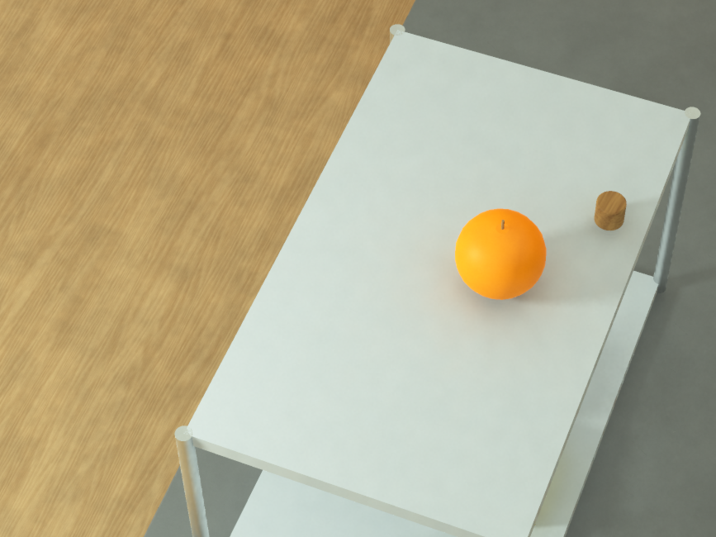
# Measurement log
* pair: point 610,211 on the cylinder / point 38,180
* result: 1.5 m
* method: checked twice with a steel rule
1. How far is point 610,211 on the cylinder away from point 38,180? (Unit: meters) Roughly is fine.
Based on your figure, 1.5 m.
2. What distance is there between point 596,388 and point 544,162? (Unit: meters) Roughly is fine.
0.3 m
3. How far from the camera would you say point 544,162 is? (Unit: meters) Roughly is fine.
1.8 m.
